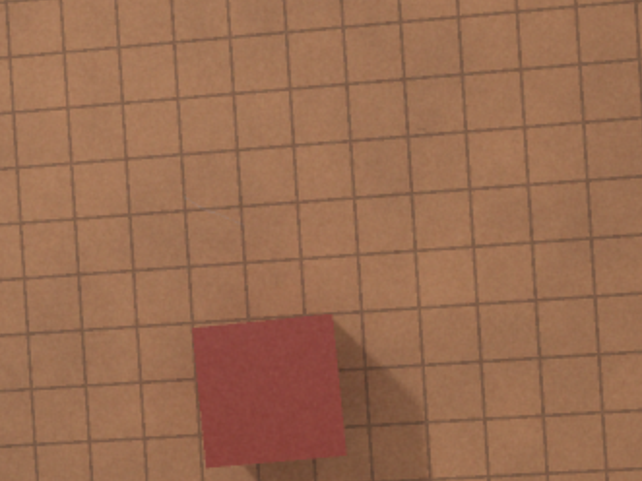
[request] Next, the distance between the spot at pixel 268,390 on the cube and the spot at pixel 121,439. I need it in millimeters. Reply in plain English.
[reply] Around 89 millimeters.
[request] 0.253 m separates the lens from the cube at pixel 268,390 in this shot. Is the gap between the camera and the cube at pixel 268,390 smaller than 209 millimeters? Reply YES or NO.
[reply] NO
